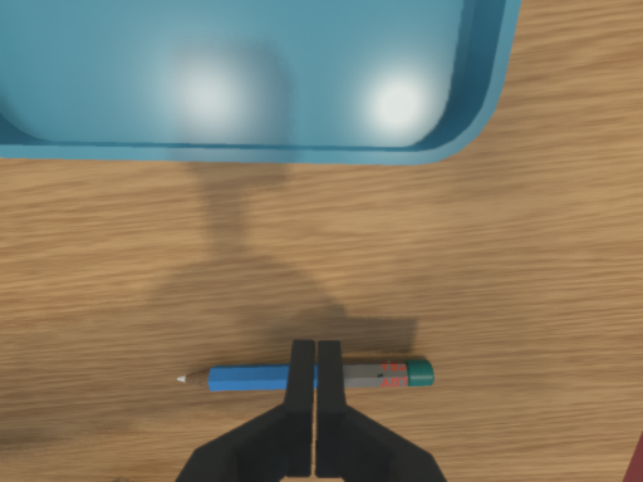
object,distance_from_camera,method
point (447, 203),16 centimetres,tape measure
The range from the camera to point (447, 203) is 16 centimetres.
